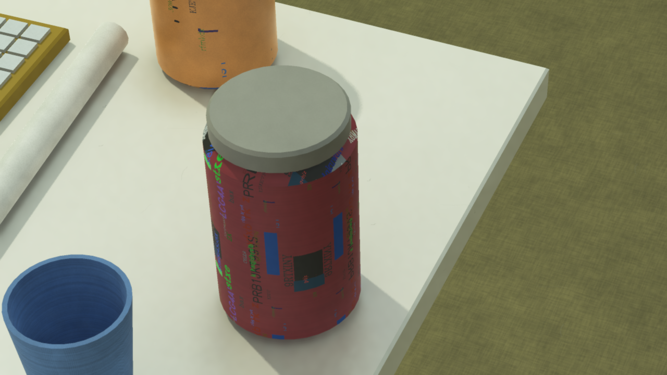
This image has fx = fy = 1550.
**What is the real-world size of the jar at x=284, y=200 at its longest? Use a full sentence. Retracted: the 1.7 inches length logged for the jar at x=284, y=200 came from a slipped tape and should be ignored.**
The longest visible dimension of the jar at x=284, y=200 is 6.5 inches.

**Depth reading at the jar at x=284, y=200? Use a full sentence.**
Along the camera's viewing axis, the jar at x=284, y=200 is 33.7 inches out.

